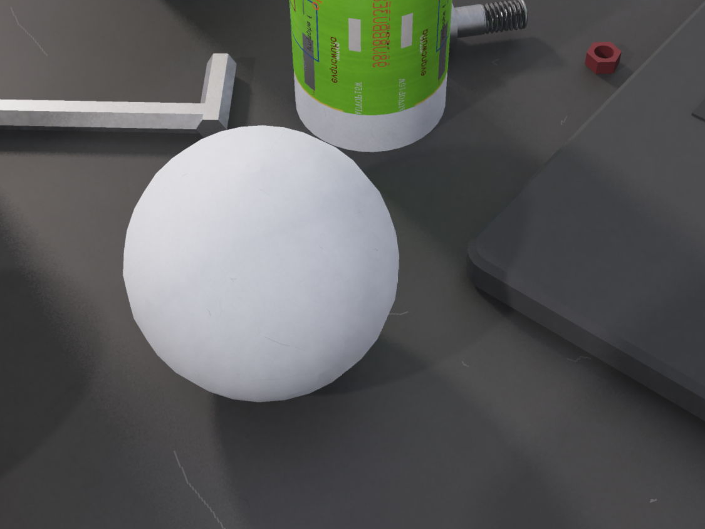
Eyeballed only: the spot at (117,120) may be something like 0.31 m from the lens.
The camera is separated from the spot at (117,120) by 0.384 m.
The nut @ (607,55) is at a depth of 0.408 m.
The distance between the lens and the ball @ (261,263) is 0.278 m.
